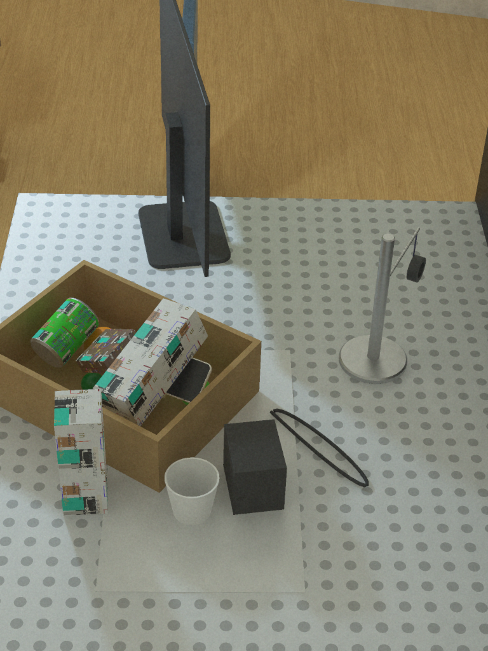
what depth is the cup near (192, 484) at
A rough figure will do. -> About 2 m from the camera.
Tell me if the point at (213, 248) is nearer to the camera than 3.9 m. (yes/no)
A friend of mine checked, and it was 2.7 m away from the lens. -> Yes
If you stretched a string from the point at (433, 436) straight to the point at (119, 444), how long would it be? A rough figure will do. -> 0.6 m
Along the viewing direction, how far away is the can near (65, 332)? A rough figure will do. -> 2.3 m from the camera.
